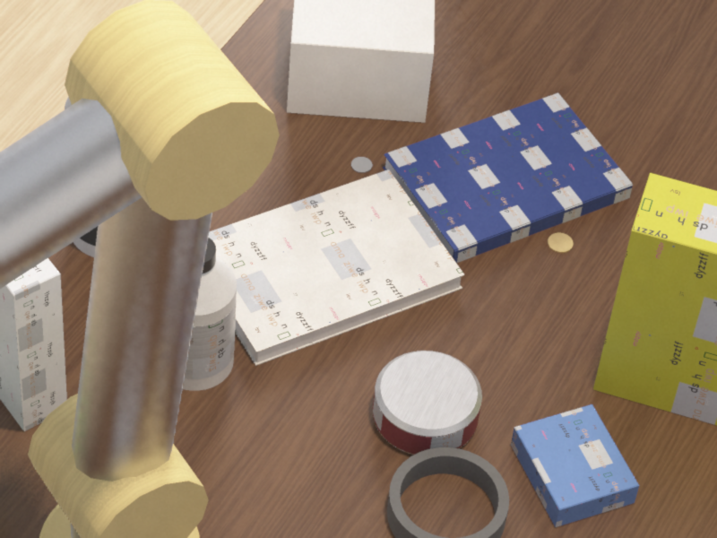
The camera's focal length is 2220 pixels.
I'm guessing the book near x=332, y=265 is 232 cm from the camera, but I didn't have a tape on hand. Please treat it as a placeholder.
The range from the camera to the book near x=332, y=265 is 185 cm.
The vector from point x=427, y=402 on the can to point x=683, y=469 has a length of 21 cm.
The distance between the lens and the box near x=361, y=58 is 194 cm.
